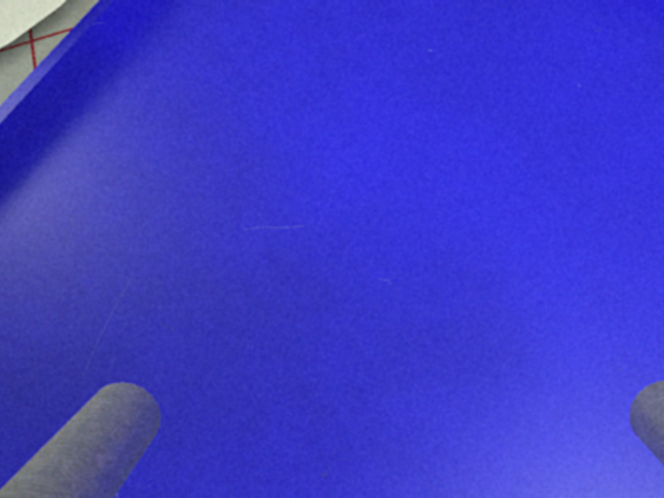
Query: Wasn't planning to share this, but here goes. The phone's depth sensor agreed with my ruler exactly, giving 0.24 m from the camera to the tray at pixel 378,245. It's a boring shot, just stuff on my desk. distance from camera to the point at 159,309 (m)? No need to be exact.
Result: 0.24 m
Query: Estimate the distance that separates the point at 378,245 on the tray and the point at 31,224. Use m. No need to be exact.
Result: 0.16 m
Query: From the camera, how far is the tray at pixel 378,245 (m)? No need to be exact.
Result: 0.24 m
